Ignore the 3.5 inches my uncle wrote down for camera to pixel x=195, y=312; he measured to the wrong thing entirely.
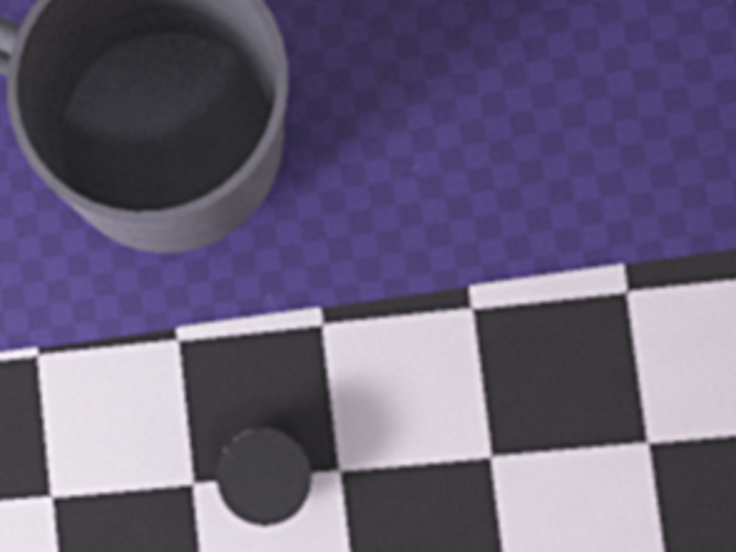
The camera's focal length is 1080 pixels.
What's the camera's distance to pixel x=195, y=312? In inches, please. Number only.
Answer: 15.8
